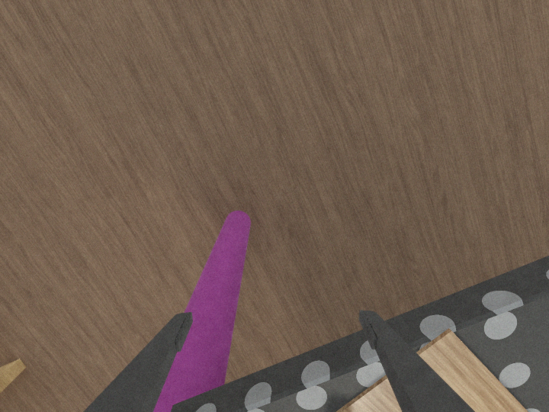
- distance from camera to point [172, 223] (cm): 101.4
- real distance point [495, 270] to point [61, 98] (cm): 163.7
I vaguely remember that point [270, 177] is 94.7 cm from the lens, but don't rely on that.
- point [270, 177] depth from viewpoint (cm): 98
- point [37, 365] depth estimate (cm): 115.6
